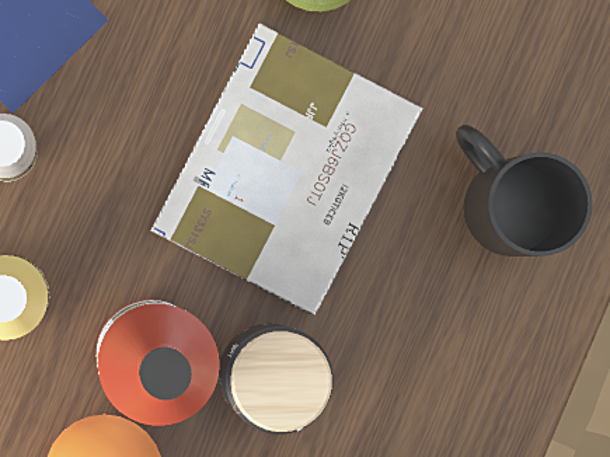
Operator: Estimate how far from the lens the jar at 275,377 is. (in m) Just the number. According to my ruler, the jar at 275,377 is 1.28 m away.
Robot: 1.28
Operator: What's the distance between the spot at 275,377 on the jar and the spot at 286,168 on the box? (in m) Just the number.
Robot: 0.14
